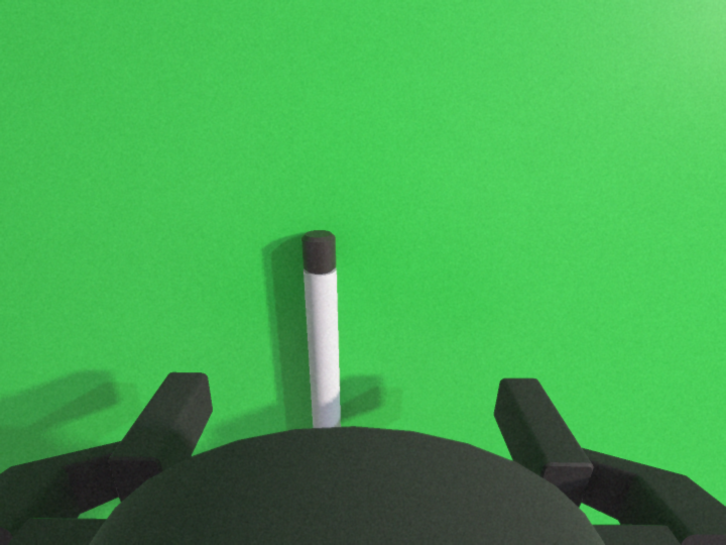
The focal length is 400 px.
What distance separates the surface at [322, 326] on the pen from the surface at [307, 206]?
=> 1.4 in
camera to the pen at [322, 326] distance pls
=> 4.6 in
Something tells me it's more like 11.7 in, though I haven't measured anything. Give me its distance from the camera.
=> 4.6 in
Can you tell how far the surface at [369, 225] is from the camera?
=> 4.5 in
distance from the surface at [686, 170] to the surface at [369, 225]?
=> 3.5 in
